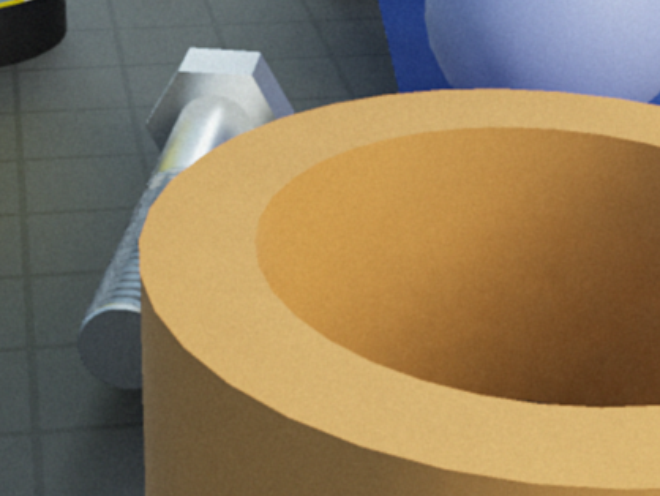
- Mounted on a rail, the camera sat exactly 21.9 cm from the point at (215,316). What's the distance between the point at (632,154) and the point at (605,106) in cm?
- Approximately 1.5 cm
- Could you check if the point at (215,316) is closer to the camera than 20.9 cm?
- No
